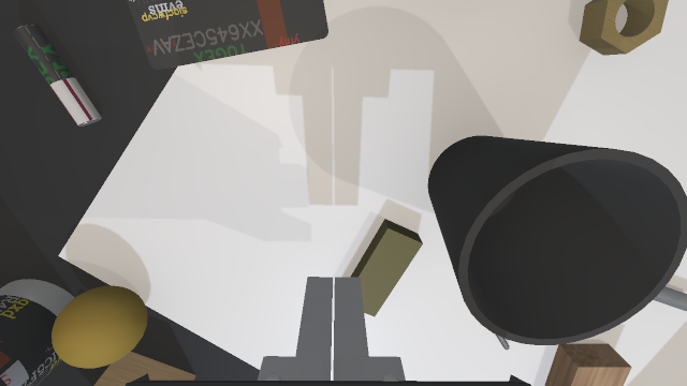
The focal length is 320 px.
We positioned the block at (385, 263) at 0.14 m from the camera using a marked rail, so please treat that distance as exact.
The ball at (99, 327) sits 0.13 m from the camera.
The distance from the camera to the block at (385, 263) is 0.14 m.
